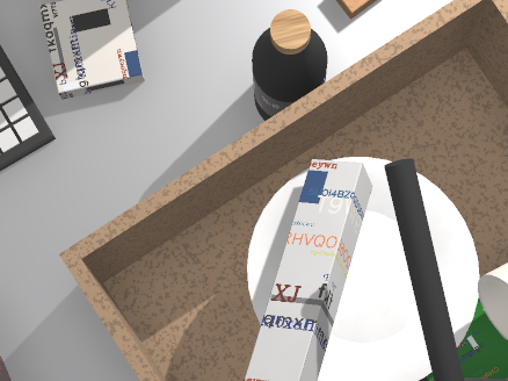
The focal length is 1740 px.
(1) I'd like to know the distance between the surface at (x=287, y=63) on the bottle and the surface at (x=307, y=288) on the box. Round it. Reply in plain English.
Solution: The distance is about 17 centimetres.
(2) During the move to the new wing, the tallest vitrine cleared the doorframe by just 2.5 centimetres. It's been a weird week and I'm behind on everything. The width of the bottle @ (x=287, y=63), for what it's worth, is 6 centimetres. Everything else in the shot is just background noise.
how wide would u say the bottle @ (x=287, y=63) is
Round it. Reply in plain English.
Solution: 6 centimetres
